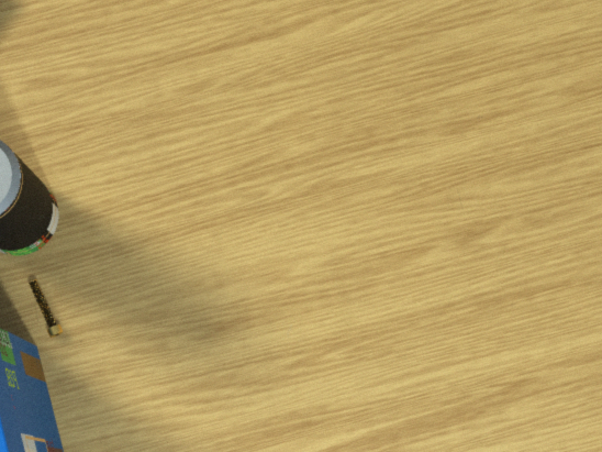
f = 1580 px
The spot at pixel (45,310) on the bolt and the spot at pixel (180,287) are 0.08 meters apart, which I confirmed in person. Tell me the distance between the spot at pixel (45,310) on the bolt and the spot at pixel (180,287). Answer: 0.08 meters
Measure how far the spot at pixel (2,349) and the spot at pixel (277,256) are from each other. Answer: Straight line: 0.187 meters.
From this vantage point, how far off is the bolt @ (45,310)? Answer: It's 0.921 meters away.
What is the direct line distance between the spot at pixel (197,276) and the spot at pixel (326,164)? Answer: Straight line: 0.102 meters.
